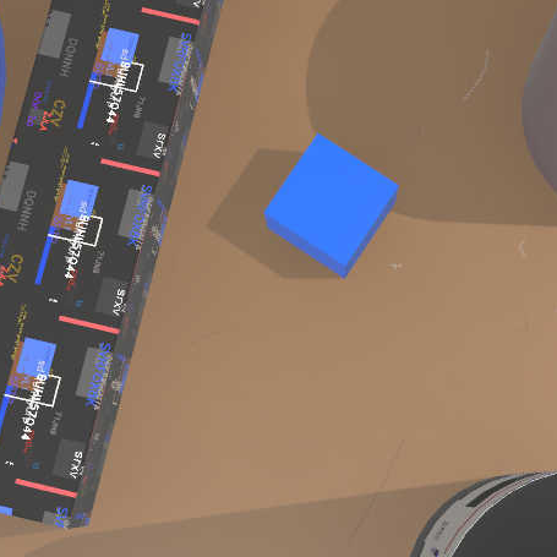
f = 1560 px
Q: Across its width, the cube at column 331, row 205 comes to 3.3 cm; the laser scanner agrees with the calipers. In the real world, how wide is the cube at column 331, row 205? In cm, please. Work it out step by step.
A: Physical size ≈ 3.3 cm (as stated)
There's nothing to calculate: the width is 3.3 cm.
